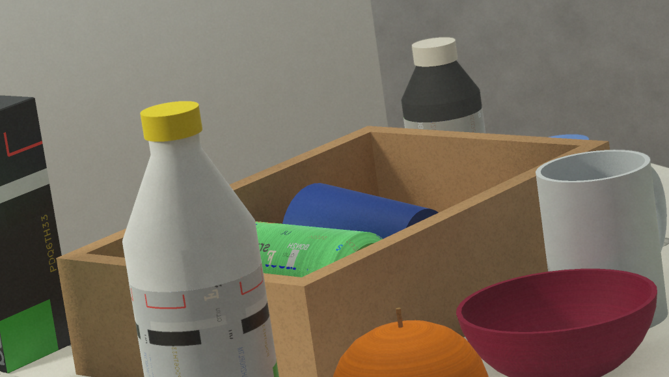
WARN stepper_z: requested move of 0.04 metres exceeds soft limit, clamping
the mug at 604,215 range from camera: 1.65 metres
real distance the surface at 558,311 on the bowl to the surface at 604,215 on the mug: 0.06 metres
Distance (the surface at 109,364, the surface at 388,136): 0.29 metres
